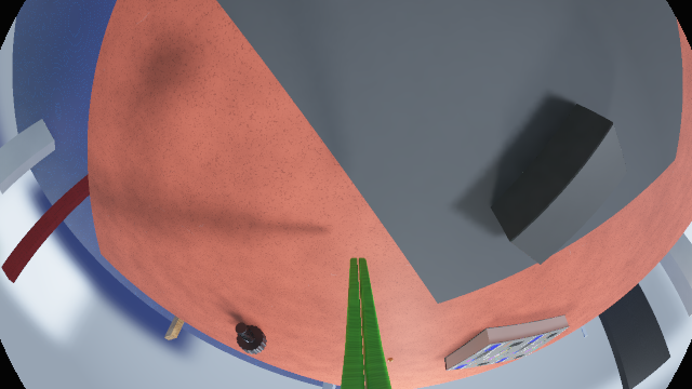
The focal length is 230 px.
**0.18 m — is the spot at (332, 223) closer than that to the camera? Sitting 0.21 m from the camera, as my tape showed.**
No.

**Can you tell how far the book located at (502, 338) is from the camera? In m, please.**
0.314 m.

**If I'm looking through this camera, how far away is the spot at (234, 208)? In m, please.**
0.212 m.

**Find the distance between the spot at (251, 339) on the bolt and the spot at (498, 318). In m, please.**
0.458 m.

